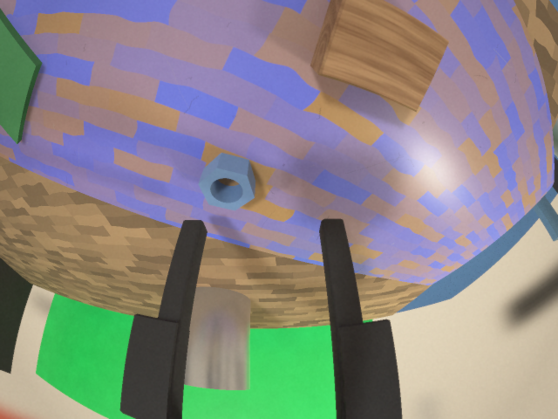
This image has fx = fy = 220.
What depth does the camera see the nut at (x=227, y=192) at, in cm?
12.1 cm

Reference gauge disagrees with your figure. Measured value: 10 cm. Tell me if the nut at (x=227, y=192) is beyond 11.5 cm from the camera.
No

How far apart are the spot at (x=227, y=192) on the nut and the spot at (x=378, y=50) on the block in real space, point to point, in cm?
8.3 cm

